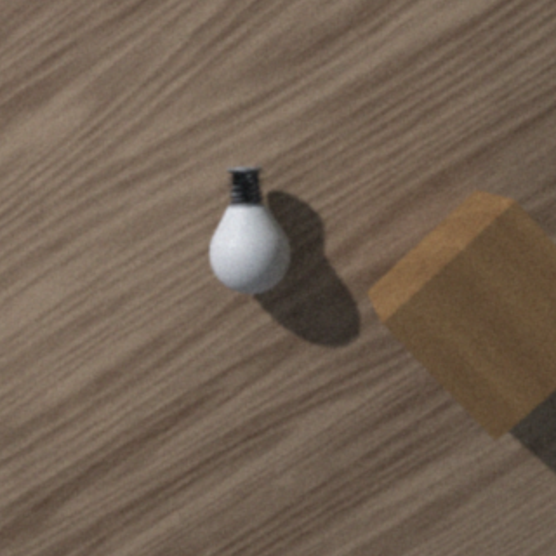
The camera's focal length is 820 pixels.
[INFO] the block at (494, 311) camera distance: 22.9cm
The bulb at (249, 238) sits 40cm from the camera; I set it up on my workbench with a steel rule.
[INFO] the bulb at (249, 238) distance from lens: 40cm
